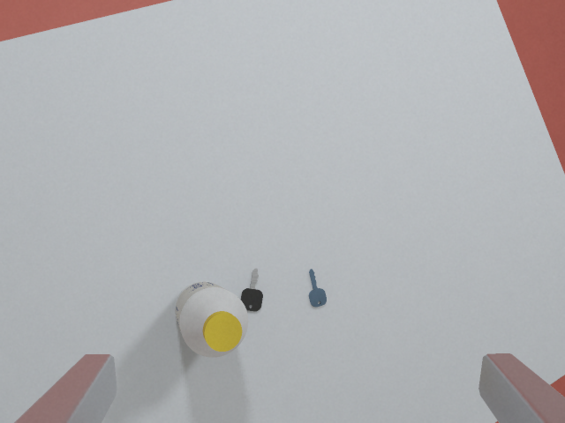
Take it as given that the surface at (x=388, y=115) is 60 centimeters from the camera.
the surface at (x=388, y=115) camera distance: 60 centimeters
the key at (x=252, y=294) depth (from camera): 52.3 centimeters
